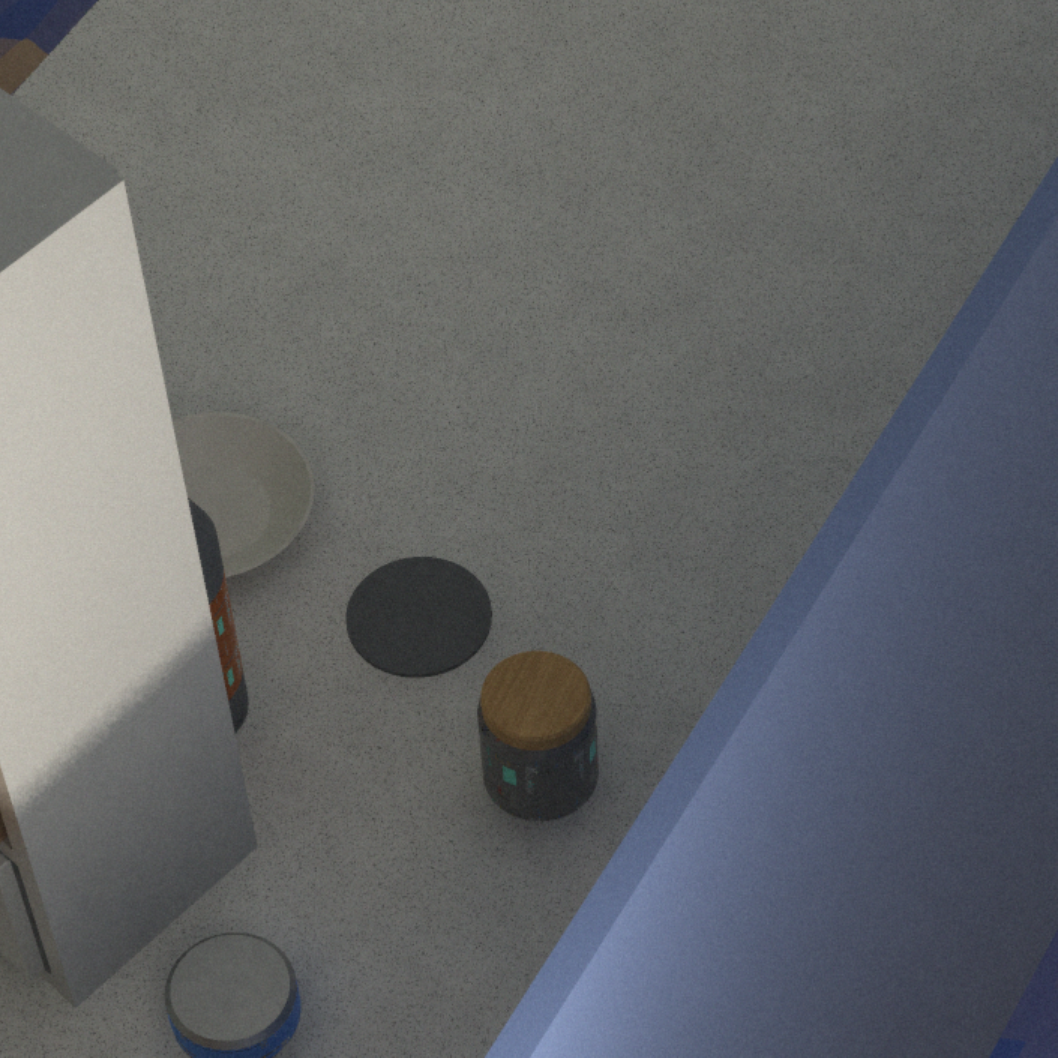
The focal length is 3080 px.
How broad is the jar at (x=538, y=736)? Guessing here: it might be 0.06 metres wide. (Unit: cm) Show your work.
Depth ≈ 200.4 cm
Edges: (480, 738), (597, 733)
Apparent span = √((597 - 480)² + (738 - 733)²) = 117 px
Physical span = depth · apparent span / focal length = 200.4 · 117 / 3080 = 7.6 cm
